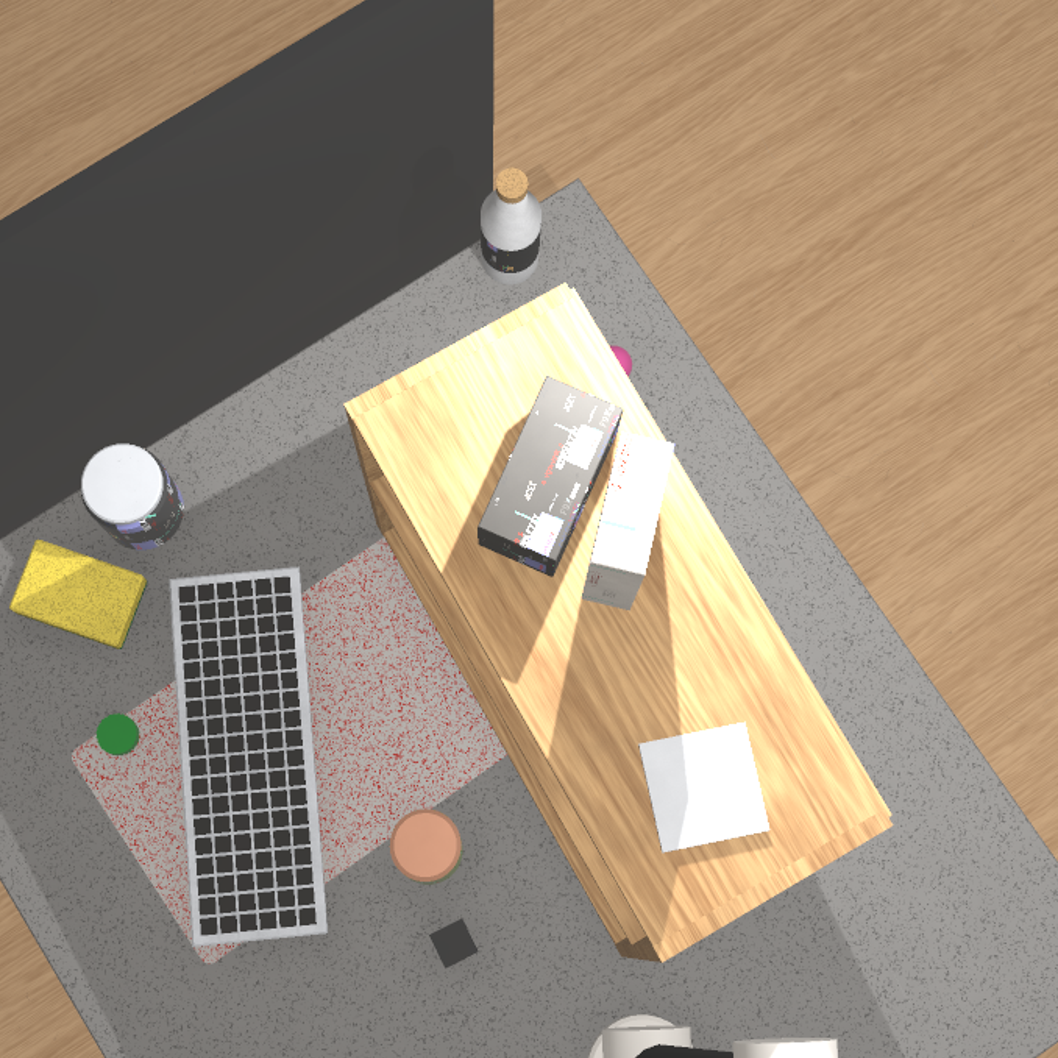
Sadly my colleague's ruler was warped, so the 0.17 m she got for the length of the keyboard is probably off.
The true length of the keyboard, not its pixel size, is 0.36 m.
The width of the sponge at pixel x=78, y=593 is 0.08 m.
